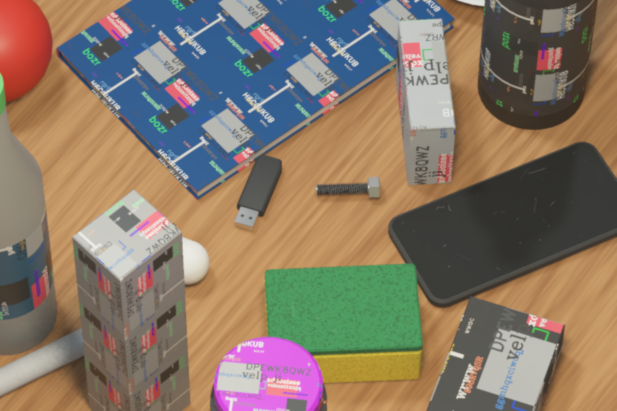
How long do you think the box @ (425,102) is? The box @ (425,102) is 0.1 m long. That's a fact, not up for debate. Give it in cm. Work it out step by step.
Physical size: about 10.0 cm (from the question)
There's nothing to calculate: the length is 10.0 cm.
